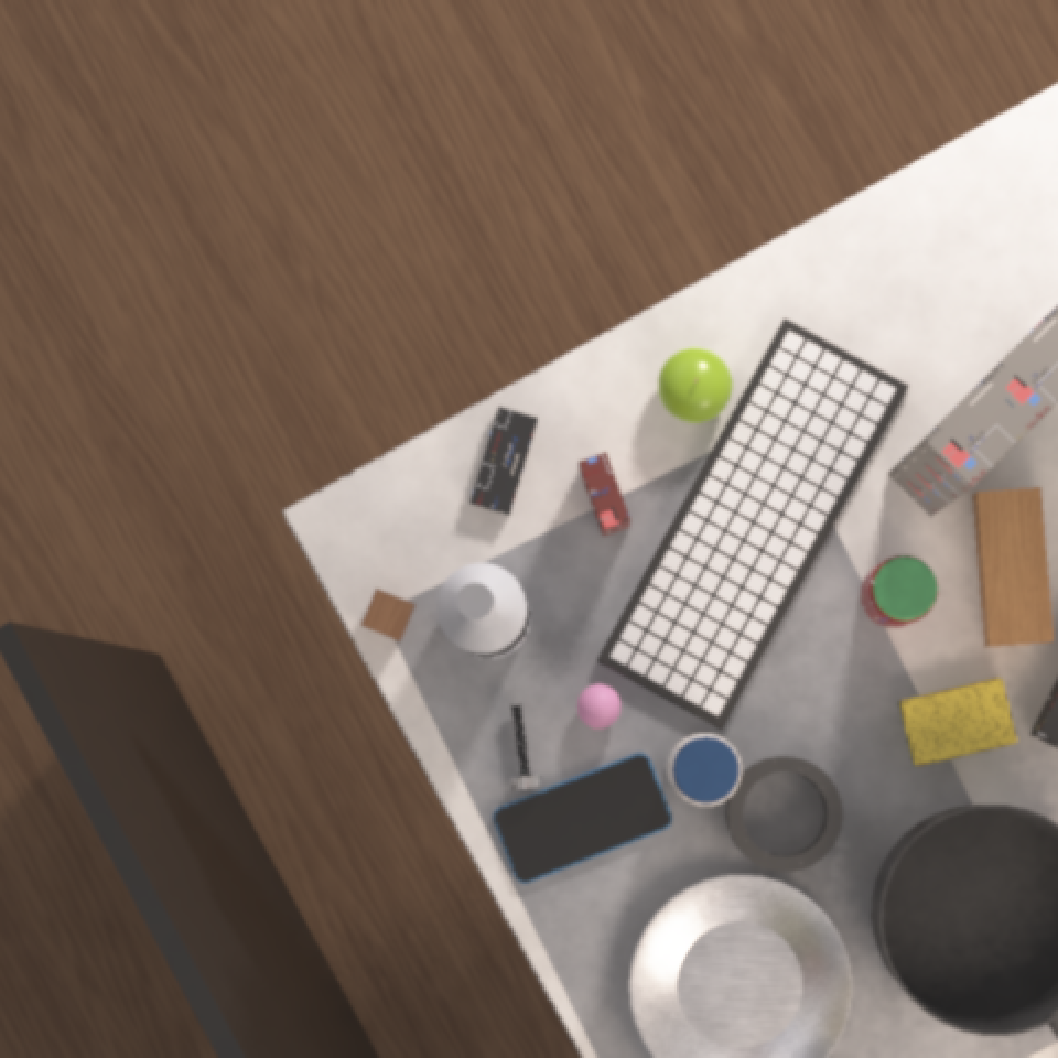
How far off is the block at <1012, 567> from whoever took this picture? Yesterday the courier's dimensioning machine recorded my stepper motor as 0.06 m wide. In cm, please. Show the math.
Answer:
Physical span ≈ 6.0 cm
Edges: (980, 569), (1046, 564)
Span in the image = sqrt((1046 - 980)^2 + (569 - 564)^2) = 66 px
Focal length ≈ 2960 px
Distance from the camera = focal length * physical span / span in the image = 2960 * 6.0 / 66 = 269.1 cm
